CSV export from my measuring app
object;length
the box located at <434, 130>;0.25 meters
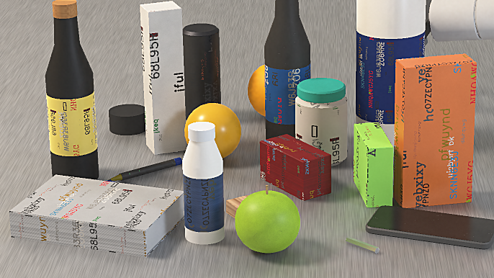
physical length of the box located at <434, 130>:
0.25 meters
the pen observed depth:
2.44 meters
